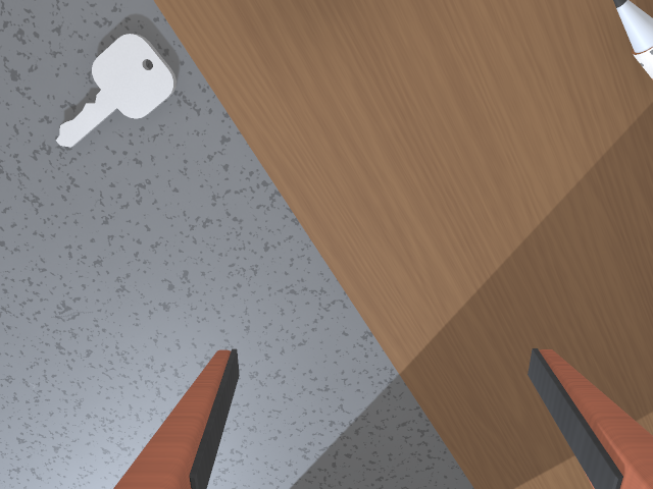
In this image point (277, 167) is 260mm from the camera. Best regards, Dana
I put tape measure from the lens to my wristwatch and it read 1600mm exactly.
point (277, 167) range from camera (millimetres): 260
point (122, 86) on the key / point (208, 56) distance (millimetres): 45
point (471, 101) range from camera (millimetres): 245
